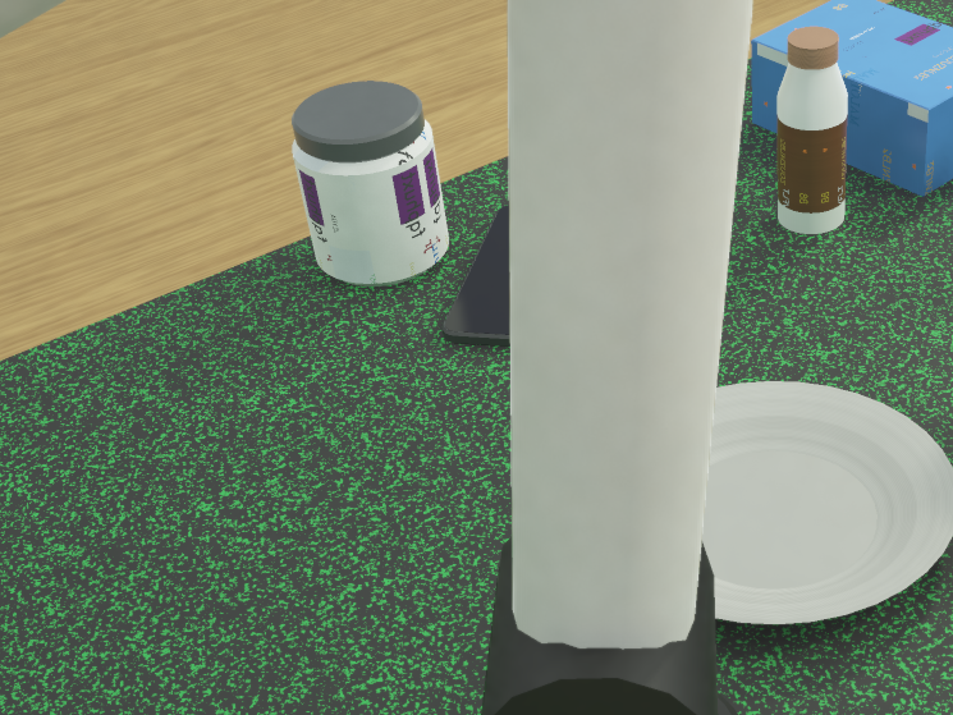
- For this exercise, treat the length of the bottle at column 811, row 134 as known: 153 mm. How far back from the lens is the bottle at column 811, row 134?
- roughly 1188 mm
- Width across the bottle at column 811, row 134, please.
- roughly 50 mm
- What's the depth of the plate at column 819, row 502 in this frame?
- roughly 1003 mm
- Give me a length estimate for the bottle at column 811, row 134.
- 153 mm
